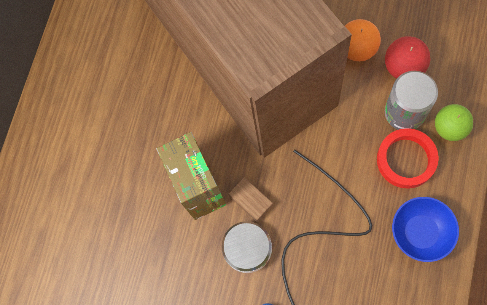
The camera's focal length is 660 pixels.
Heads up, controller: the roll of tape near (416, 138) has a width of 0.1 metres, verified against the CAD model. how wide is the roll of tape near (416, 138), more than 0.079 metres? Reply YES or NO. YES
